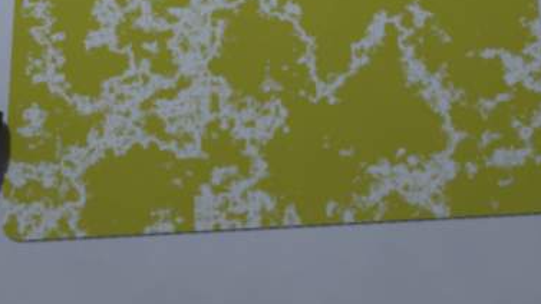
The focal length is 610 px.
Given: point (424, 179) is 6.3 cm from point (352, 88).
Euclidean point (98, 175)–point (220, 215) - 7.3 cm
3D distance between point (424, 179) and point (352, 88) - 6.3 cm
